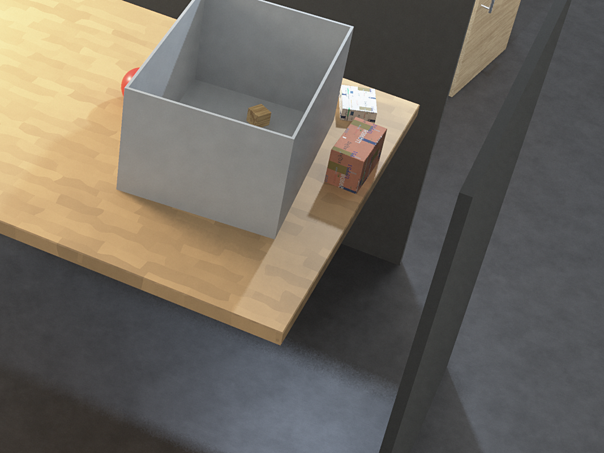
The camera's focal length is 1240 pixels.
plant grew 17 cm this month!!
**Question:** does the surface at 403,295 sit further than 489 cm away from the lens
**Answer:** no

